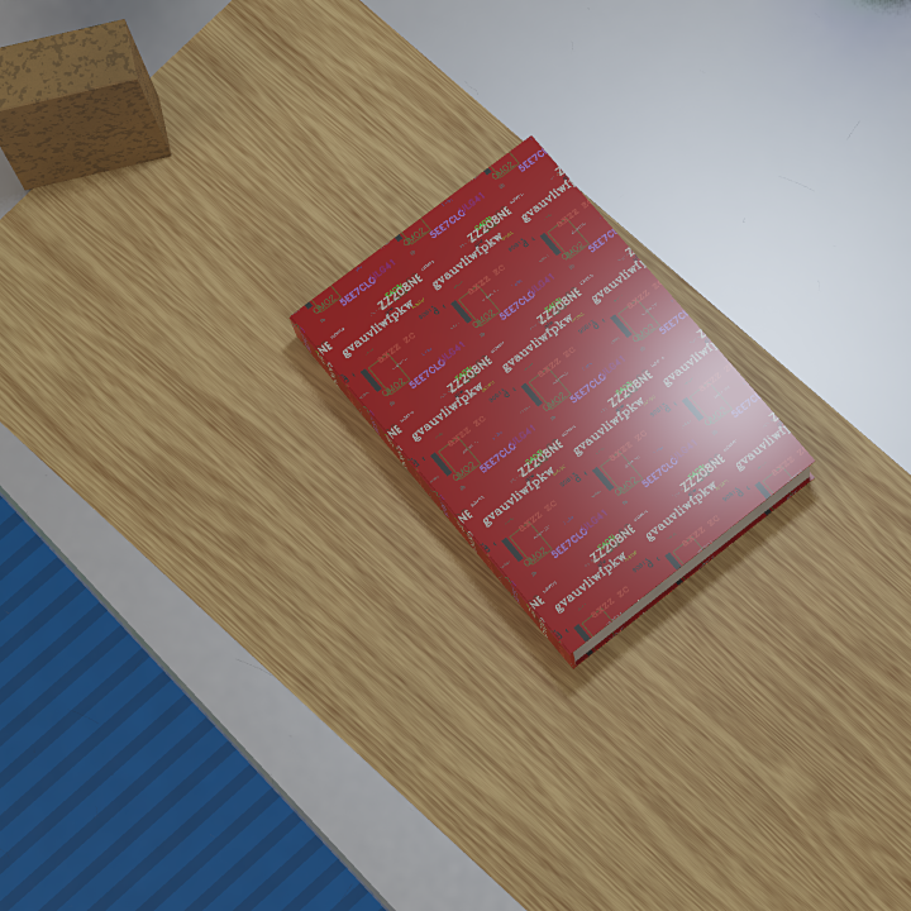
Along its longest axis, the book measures 0.21 m.
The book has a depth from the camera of 1.54 m.
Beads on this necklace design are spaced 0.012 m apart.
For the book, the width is 0.15 m.
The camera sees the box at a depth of 1.53 m.
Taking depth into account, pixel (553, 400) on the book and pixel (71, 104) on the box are 0.26 m apart.
